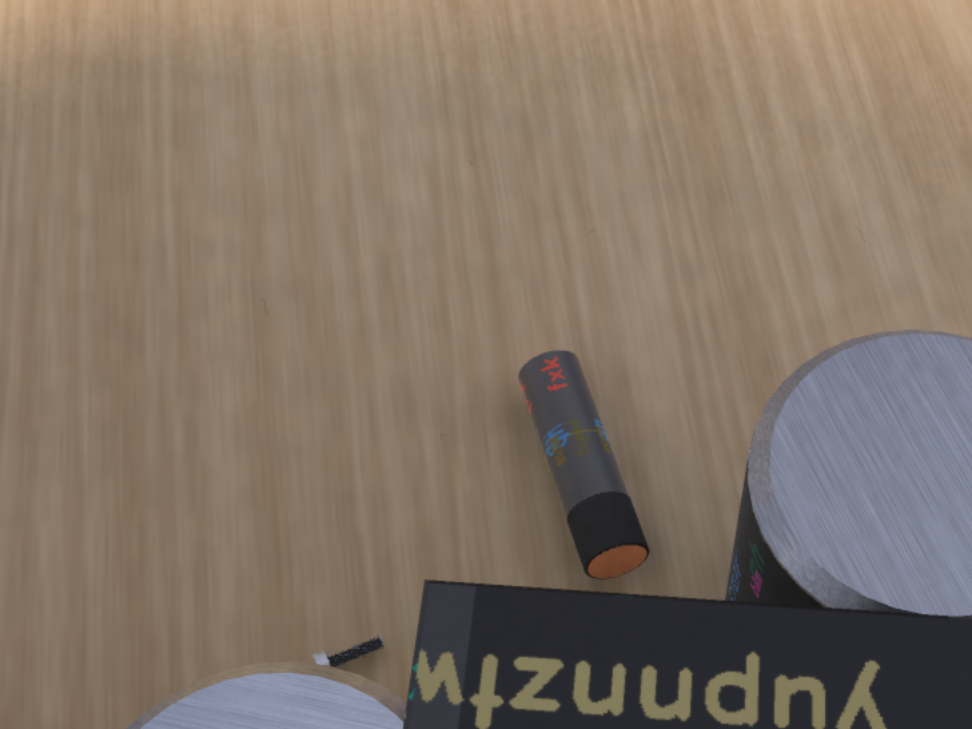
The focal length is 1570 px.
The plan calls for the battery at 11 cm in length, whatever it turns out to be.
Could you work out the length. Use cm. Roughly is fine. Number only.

7

